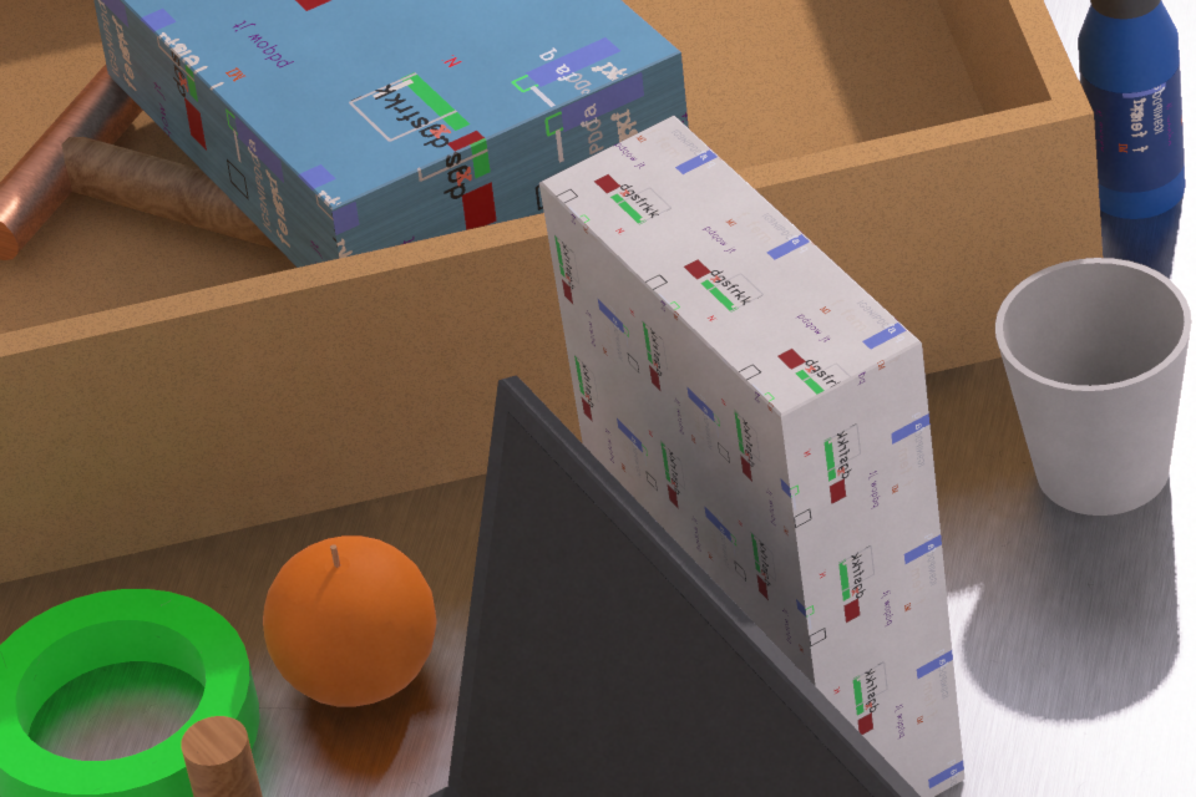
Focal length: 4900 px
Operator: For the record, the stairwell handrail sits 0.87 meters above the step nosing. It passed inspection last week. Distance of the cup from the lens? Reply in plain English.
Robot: The cup sits about 1.99 meters away.
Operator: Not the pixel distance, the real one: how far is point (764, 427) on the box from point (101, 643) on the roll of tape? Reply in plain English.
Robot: My estimate is 0.37 meters.
